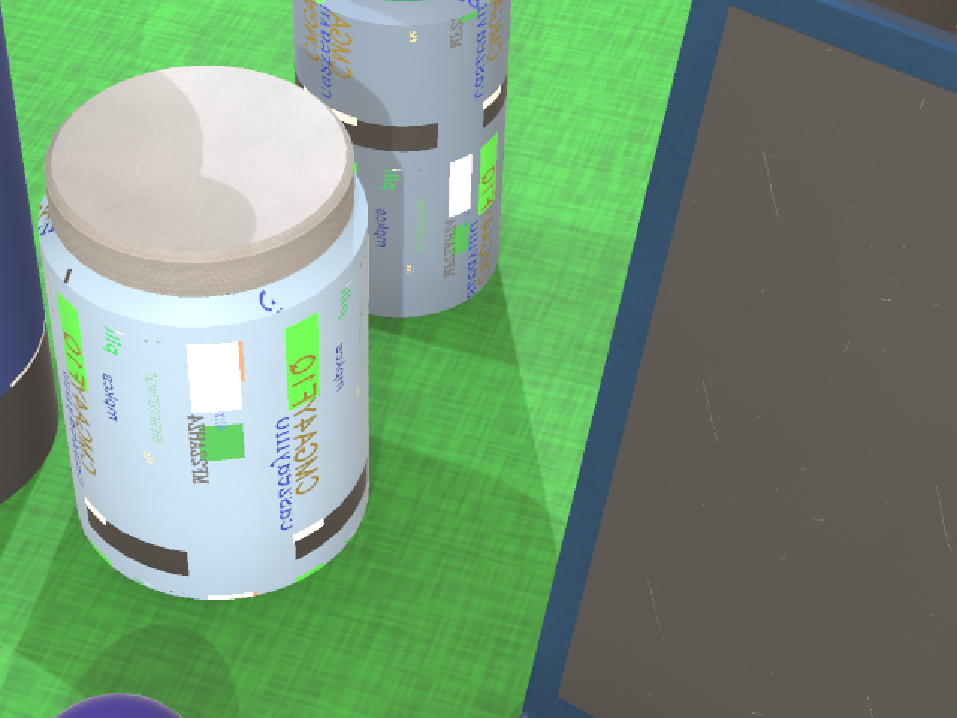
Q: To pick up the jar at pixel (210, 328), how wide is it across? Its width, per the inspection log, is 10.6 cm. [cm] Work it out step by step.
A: Physical size: about 10.6 cm (your figure)
There's nothing to calculate: the width is 10.6 cm.
